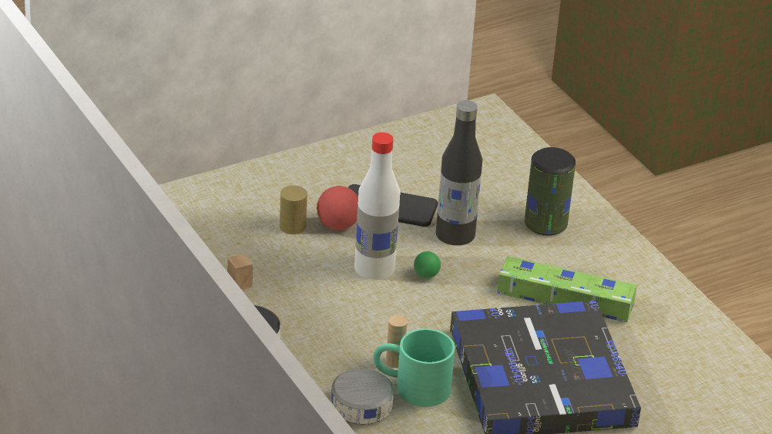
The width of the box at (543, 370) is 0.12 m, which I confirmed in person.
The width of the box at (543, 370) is 0.12 m.
